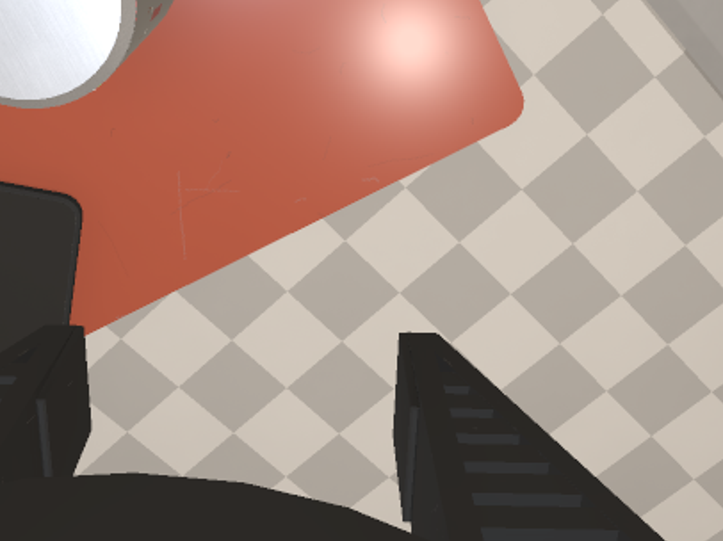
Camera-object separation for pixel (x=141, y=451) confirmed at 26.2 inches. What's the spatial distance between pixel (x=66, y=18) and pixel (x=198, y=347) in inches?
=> 11.7
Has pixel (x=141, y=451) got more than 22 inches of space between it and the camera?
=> yes
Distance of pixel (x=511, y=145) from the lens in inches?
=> 22.8
